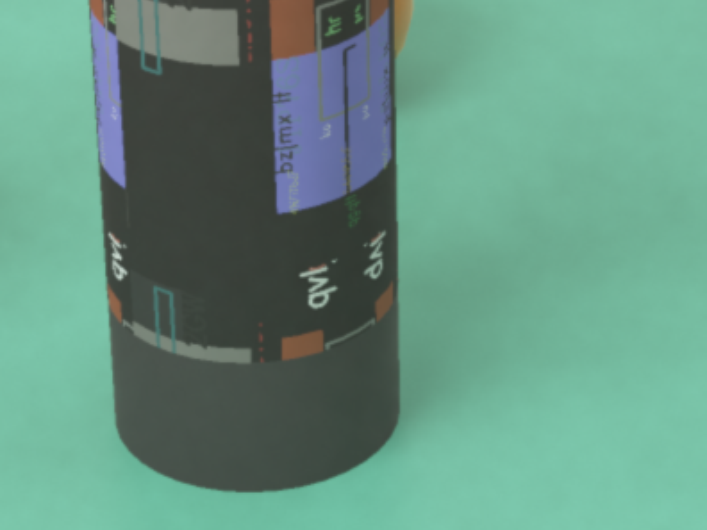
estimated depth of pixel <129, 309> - 37 inches
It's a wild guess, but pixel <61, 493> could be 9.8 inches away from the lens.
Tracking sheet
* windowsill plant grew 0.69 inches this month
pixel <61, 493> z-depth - 37.5 inches
